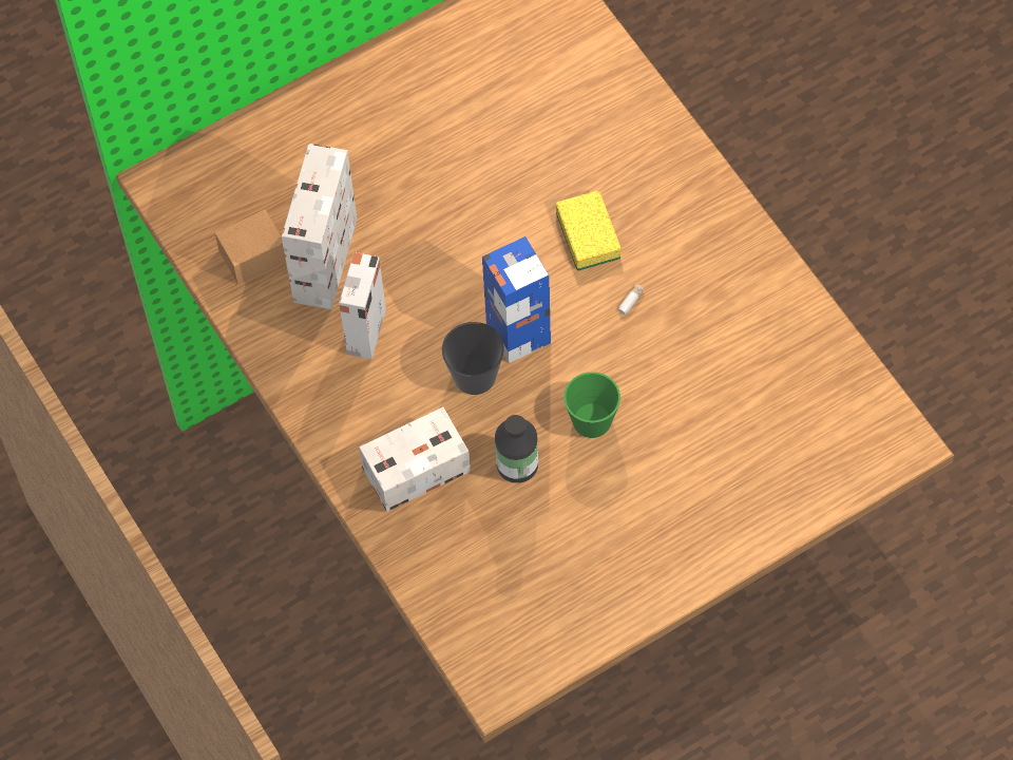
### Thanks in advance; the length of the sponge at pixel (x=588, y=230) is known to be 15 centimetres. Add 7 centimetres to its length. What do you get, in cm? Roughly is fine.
22 centimetres

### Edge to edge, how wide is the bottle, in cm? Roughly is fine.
8 centimetres

